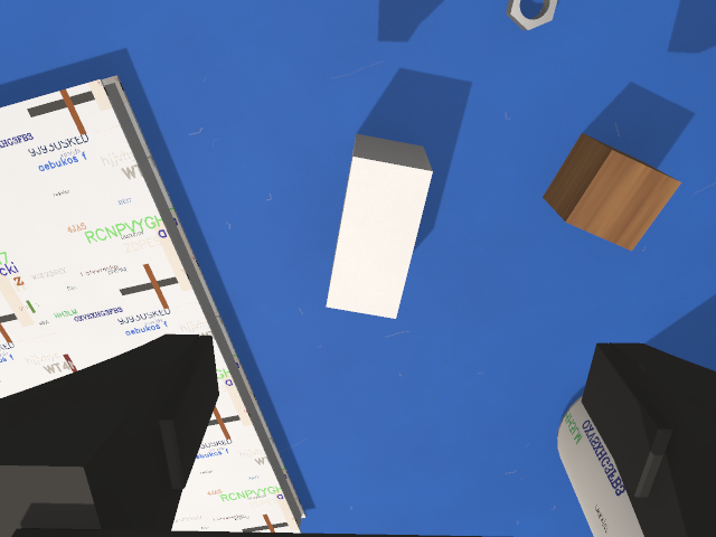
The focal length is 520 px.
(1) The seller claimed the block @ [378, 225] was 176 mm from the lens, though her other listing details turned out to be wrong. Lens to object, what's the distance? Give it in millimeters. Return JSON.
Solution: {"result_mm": 161}
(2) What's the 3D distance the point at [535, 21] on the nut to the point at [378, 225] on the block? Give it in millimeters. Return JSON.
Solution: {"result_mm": 78}
